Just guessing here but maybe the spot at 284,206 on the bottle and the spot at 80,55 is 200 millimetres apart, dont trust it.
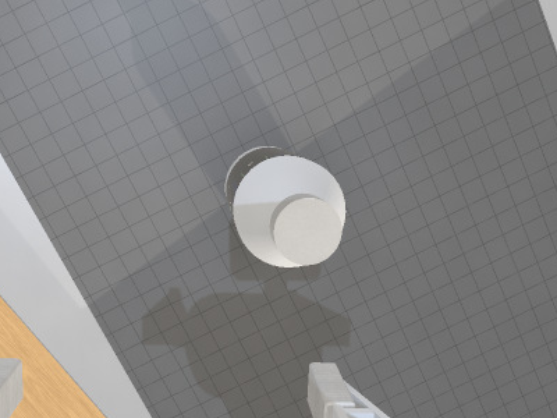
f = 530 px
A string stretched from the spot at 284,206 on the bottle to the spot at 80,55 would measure 195 millimetres.
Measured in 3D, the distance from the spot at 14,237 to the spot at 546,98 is 382 millimetres.
